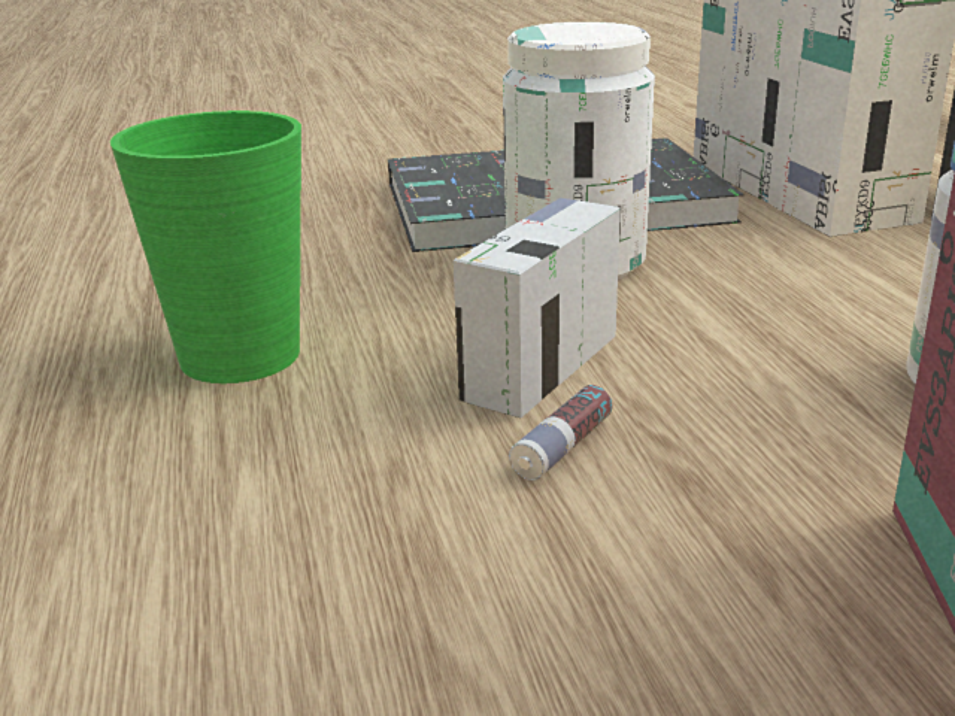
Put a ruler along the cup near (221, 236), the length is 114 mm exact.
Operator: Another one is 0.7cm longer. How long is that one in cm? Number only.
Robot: 12.1
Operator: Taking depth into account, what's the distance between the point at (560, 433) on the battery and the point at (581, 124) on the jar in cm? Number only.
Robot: 17.1
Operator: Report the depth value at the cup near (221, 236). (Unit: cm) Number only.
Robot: 39.2
